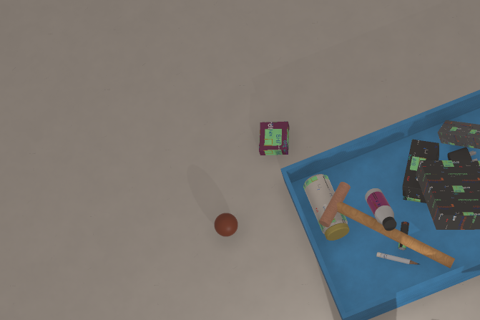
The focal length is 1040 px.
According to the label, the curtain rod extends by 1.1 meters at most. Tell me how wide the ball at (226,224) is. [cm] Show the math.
Depth ≈ 245.4 cm
Edge pixels: (217, 233), (234, 216)
Apparent span = √((234 − 217)² + (233 − 216)²) = 24 px
True span = depth × apparent span / focal length = 245.4 × 24 / 1040 = 5.7 cm
